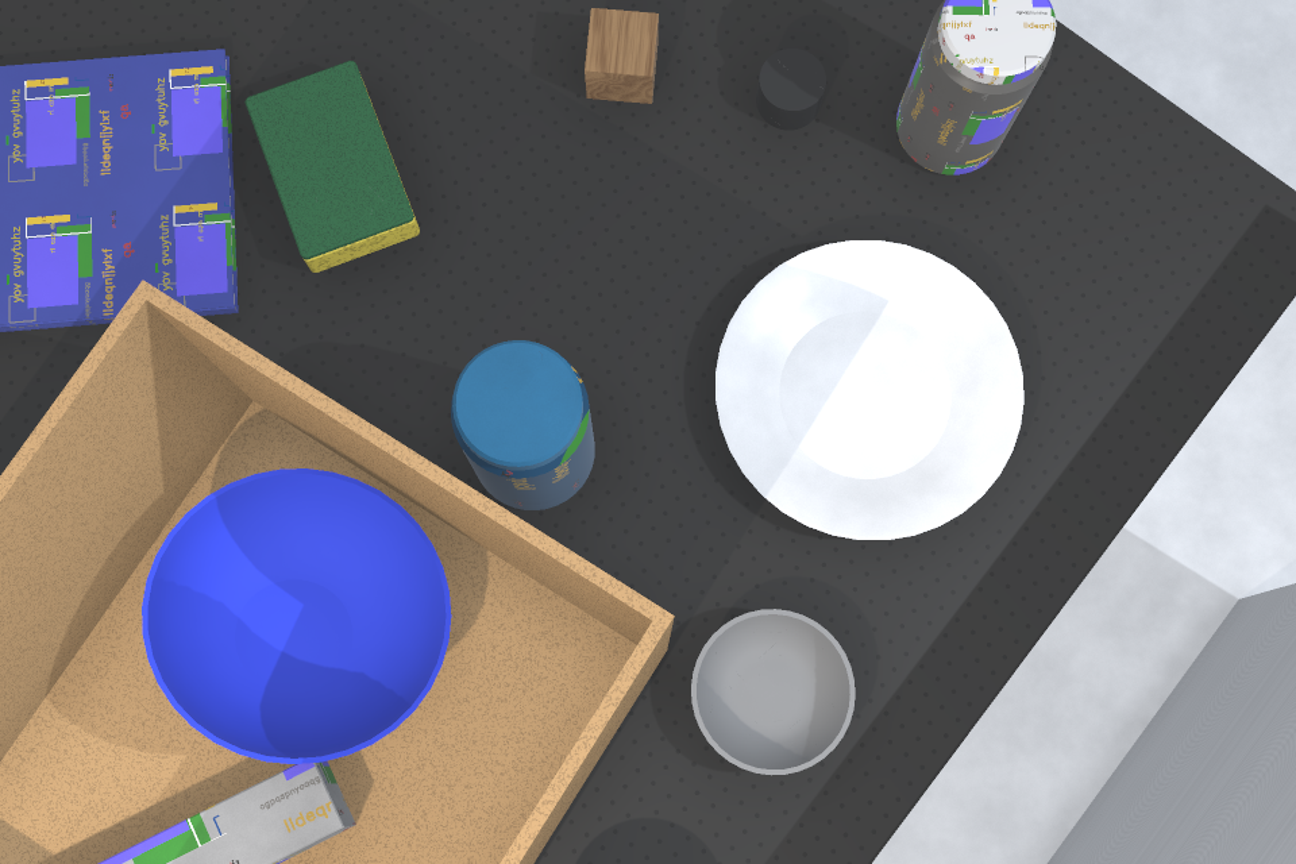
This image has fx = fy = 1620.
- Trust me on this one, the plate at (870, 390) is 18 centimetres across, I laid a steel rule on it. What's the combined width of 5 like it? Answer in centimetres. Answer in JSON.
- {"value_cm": 90}
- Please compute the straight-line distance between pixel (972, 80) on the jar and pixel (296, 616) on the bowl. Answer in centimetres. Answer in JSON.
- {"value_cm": 48.2}
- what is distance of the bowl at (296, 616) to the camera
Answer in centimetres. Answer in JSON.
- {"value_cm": 92.9}
